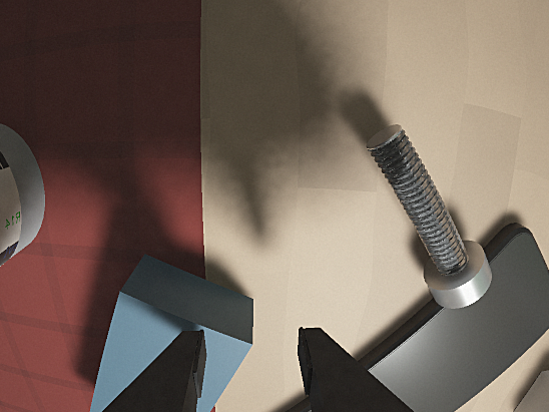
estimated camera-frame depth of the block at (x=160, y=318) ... 89 millimetres.
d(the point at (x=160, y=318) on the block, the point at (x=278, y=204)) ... 49 millimetres.
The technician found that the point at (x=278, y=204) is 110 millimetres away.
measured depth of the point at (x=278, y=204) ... 110 millimetres.
